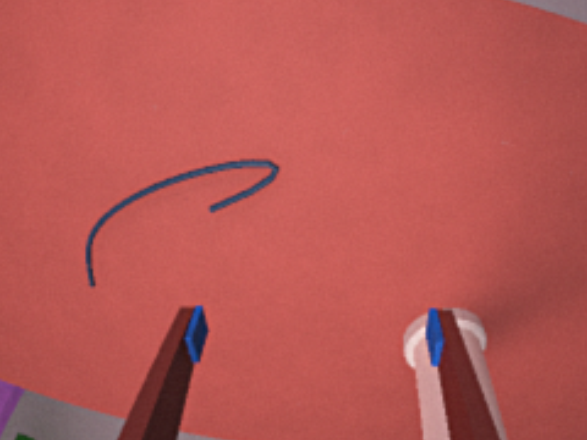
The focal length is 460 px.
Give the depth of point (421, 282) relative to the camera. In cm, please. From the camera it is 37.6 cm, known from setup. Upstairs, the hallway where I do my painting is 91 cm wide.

37.6 cm

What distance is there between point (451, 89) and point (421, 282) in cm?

16.8 cm

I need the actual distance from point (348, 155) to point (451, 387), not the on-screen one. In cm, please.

23.2 cm

